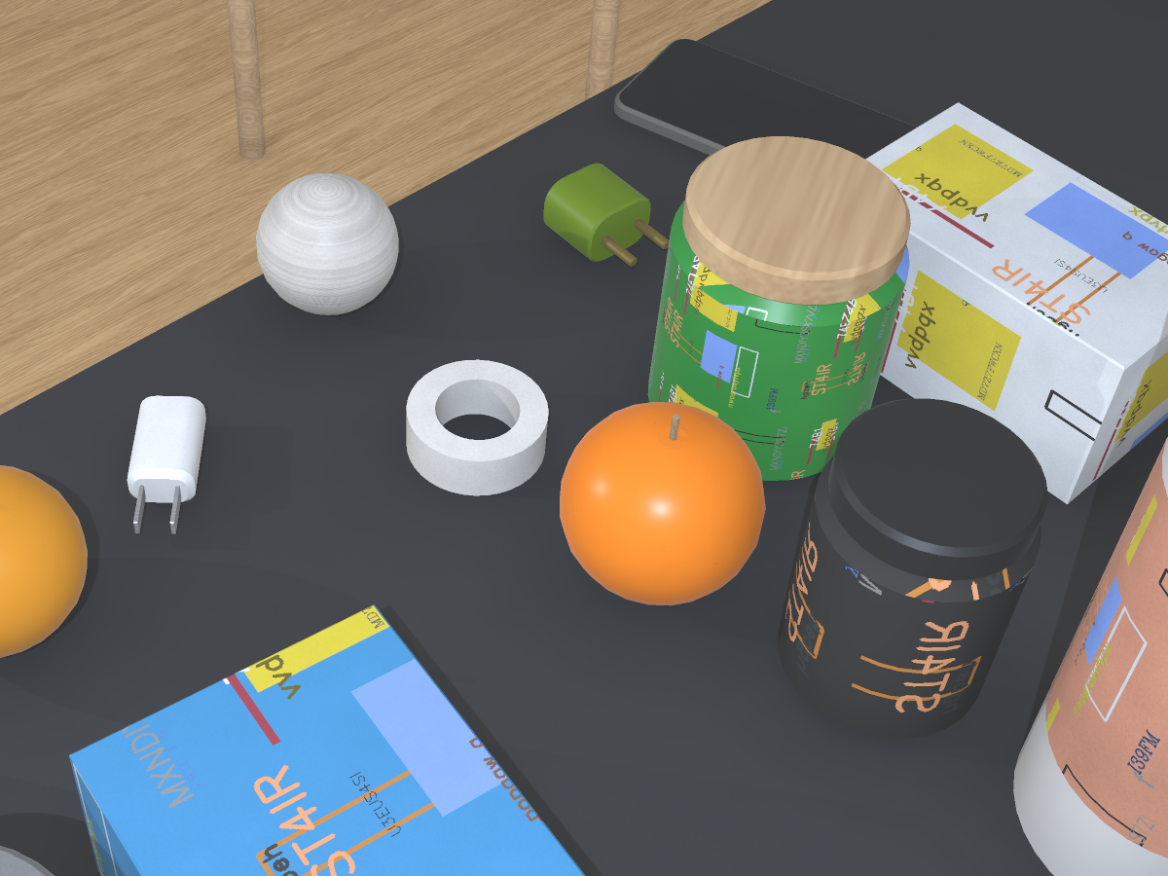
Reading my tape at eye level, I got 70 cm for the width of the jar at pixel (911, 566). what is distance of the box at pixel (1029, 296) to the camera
632 millimetres

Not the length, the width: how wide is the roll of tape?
52 millimetres

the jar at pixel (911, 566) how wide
70 cm can't be right. It looks like about 70 millimetres.

